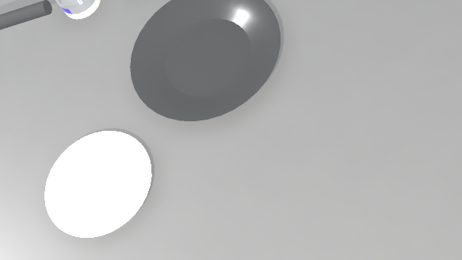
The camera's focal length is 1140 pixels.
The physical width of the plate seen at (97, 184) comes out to 0.16 meters.
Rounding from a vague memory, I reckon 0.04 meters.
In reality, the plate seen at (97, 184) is 0.16 meters wide.
